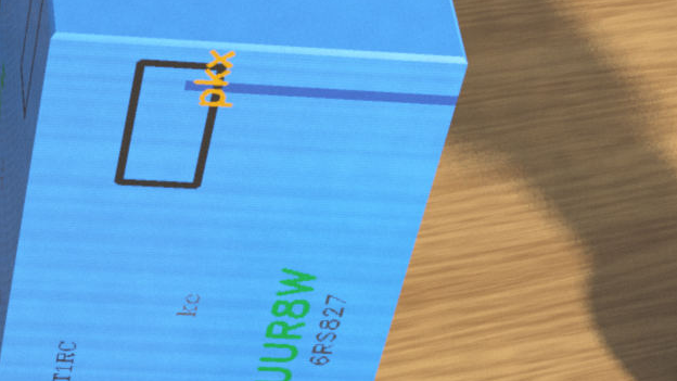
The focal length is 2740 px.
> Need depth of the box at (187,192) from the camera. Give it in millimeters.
478 mm
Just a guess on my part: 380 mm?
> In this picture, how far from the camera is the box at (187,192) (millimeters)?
478 mm
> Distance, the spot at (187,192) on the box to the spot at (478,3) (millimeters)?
325 mm
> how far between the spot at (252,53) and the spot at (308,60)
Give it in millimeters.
10 mm
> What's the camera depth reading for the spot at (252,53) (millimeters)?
457 mm
